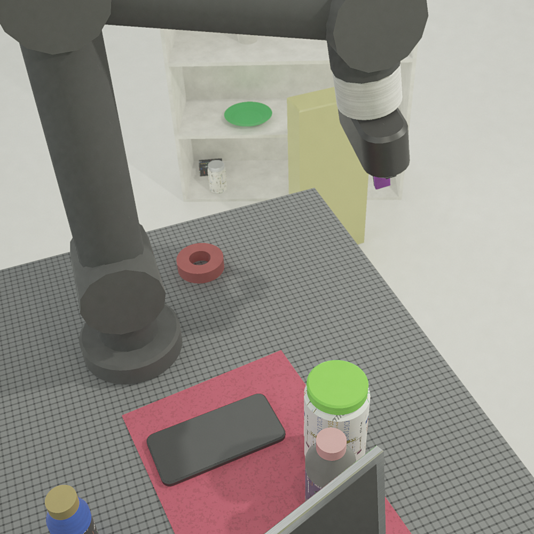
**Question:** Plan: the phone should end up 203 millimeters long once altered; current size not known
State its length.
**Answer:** Roughly 152 millimeters

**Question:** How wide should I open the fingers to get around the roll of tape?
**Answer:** Roughly 68 millimeters

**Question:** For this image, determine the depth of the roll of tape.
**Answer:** Roughly 1069 millimeters

